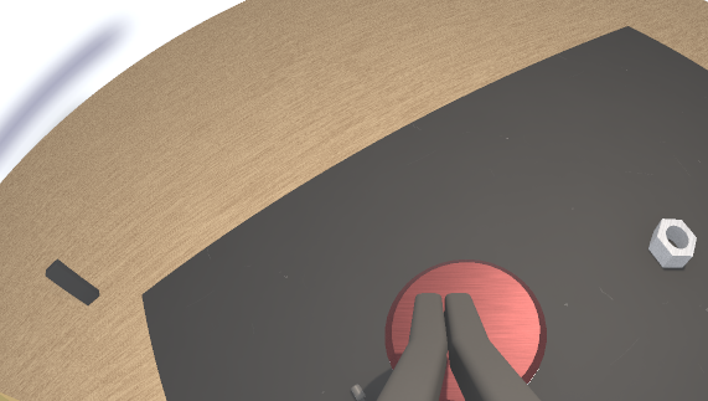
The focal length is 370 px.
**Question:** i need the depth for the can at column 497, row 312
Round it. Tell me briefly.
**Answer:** About 15 centimeters from the camera.

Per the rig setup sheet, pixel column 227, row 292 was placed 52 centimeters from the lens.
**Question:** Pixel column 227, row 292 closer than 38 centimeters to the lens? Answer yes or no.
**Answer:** no

